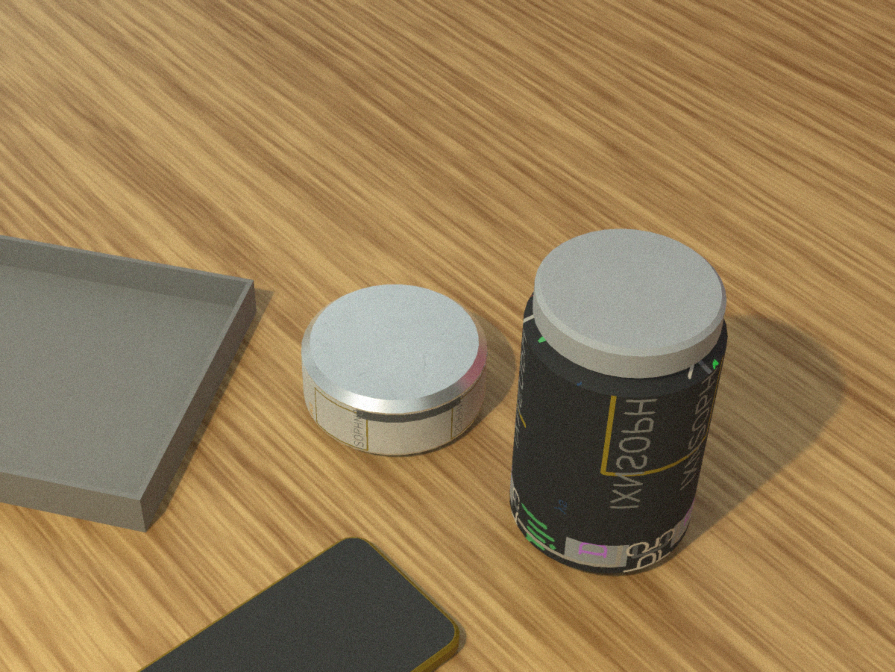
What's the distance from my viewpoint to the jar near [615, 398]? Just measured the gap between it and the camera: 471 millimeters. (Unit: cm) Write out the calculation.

Distance ≈ 47.1 cm, as given
So the depth is 47.1 cm.
